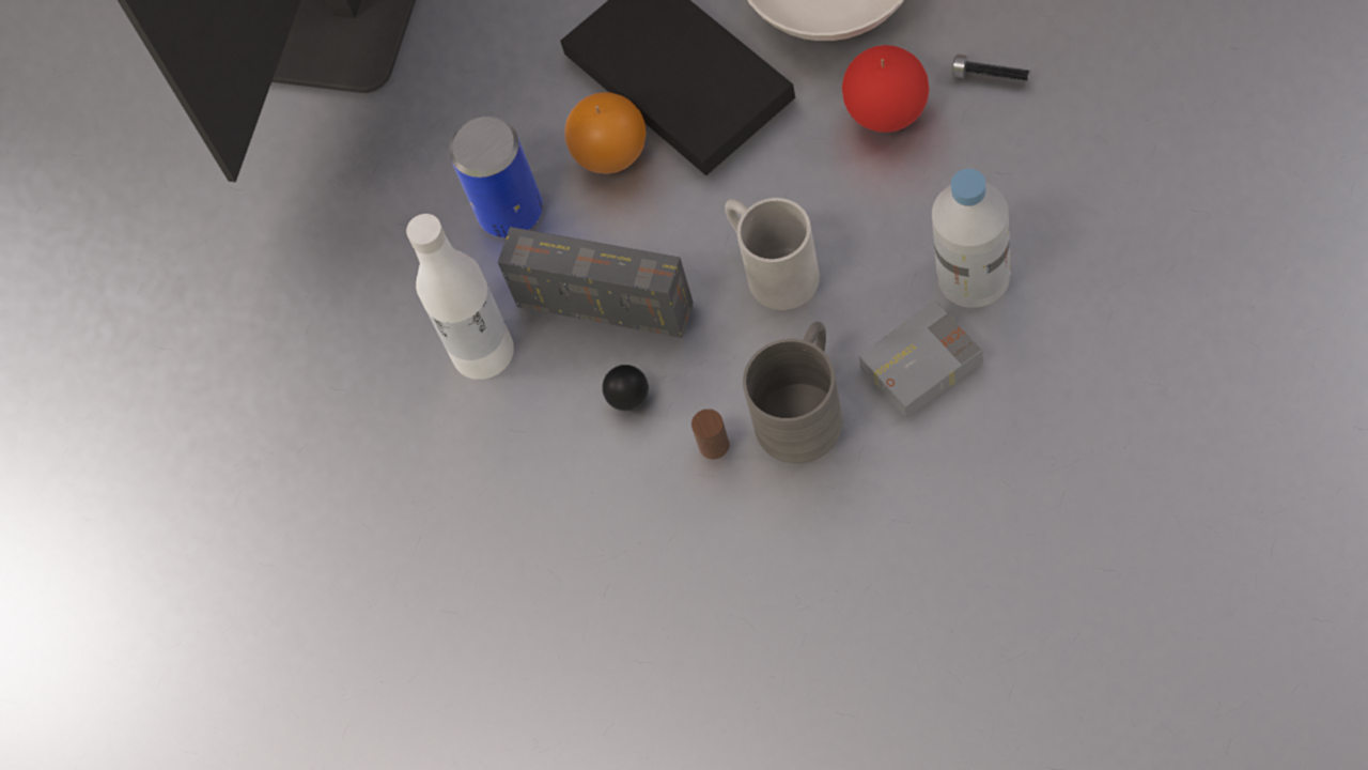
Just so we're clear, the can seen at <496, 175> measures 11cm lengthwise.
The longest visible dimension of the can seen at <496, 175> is 11cm.
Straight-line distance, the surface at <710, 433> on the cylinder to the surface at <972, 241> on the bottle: 27cm.
